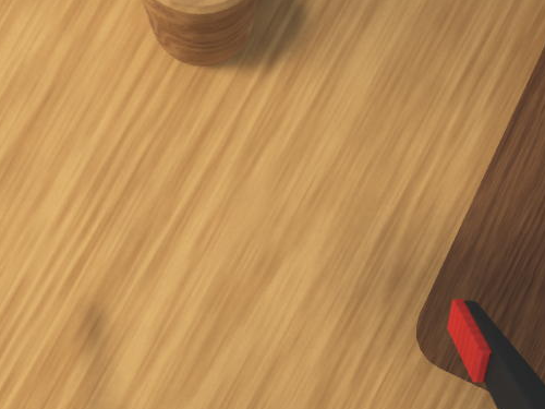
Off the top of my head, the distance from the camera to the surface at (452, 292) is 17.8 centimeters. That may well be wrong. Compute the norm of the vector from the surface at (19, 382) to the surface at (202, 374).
5.9 centimeters

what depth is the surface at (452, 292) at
18.6 centimeters

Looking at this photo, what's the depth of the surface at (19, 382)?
17.1 centimeters

